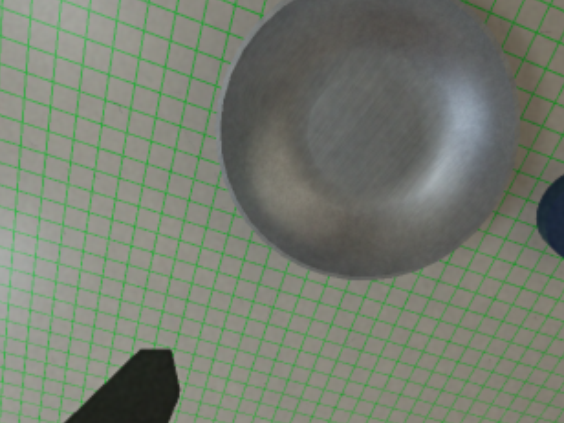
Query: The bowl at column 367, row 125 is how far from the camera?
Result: 33.8 cm.
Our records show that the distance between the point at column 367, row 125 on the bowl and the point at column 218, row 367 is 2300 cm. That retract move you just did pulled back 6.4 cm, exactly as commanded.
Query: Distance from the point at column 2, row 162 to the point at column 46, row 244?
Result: 6.4 cm.
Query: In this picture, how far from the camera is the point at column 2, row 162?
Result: 37.6 cm.
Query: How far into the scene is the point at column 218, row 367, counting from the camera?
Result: 42.2 cm.
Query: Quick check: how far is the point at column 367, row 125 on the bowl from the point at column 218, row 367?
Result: I think there's been a mix-up: it looks like 23.8 cm, not 2300 cm.
